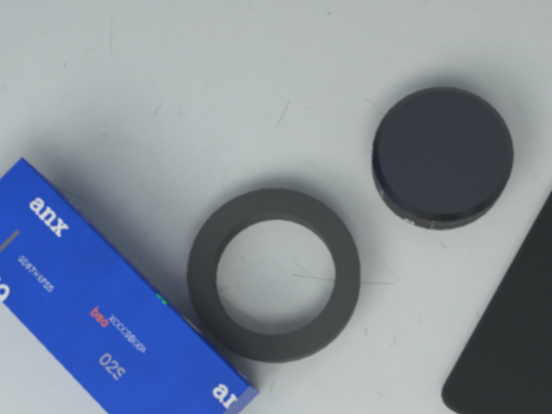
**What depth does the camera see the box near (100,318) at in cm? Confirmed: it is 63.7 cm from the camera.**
No need to estimate: it's 63.7 cm.

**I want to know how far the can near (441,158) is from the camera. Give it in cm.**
67.7 cm from the camera.

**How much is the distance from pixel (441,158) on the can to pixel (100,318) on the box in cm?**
22.6 cm

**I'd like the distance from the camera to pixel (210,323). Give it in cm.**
67.8 cm from the camera.

